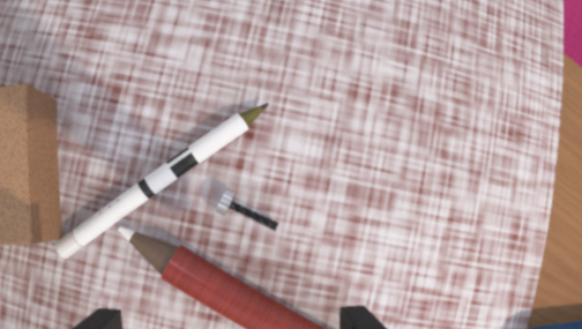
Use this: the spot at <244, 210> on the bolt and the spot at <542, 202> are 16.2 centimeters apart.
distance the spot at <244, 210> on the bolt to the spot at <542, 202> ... 16.2 centimeters
